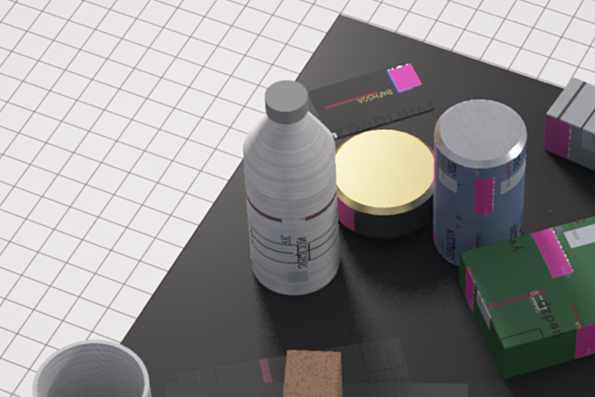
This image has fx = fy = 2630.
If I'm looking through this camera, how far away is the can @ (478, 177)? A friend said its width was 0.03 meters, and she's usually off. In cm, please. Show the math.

True size: about 6.4 cm
Endpoints: (434, 182), (524, 184)
Size in the image = sqrt((524 - 434)^2 + (184 - 182)^2) = 90 px
Depth = focal length * true size / size in the image = 2630 * 6.4 / 90 = 187.0 cm
